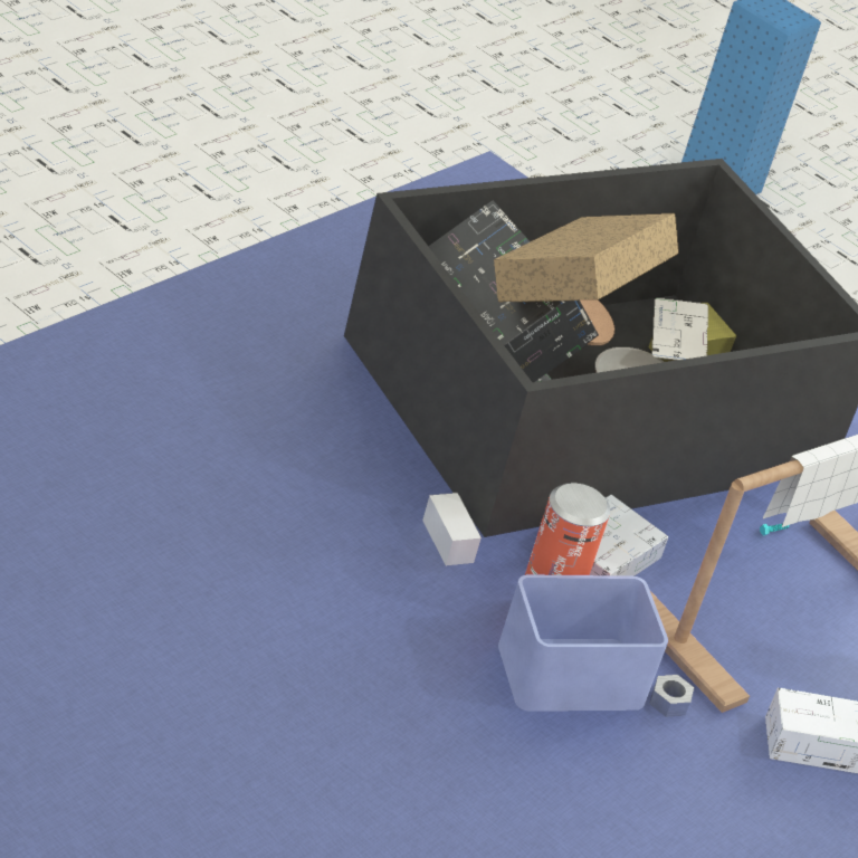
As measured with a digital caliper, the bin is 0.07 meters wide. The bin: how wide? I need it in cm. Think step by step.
True size ≈ 7.0 cm (from the question)
There's nothing to calculate: the width is 7.0 cm.
